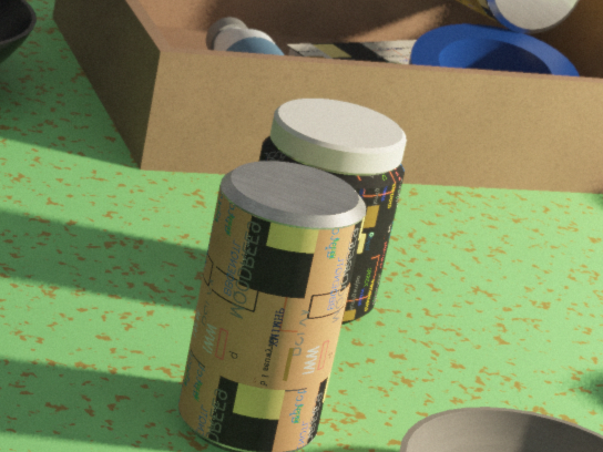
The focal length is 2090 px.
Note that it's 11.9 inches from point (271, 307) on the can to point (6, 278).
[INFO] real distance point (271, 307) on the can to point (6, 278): 11.9 inches
